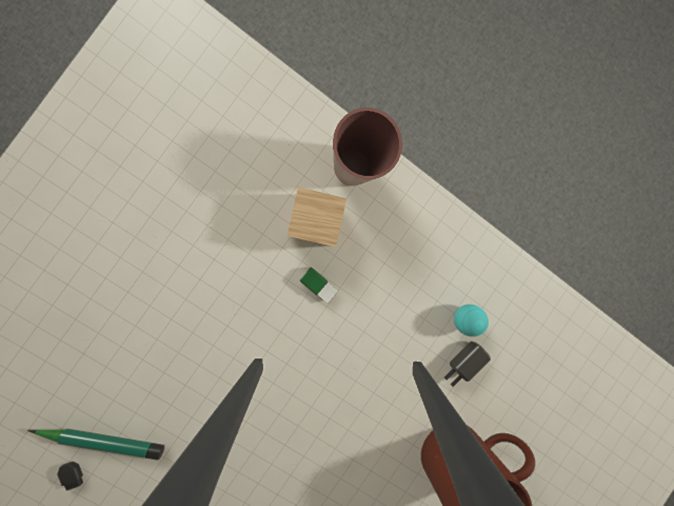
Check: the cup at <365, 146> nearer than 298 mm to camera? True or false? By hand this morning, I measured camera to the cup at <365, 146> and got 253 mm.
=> True.
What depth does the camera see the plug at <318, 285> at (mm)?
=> The depth is 262 mm.
